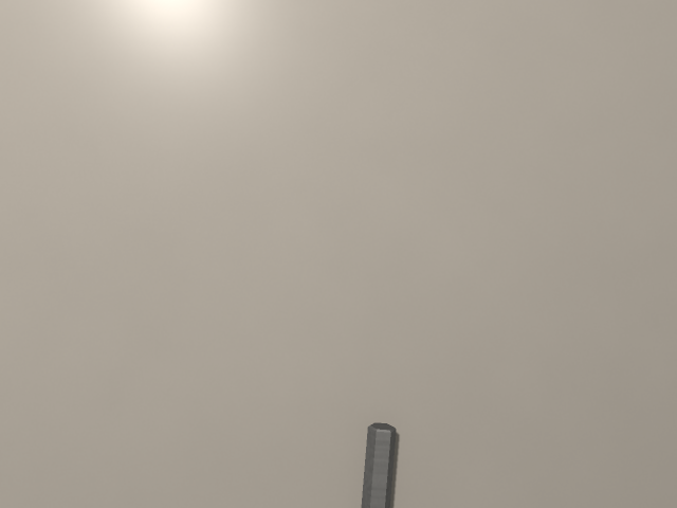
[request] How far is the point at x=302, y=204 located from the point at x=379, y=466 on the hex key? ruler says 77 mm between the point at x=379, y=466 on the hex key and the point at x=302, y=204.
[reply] 77 mm.
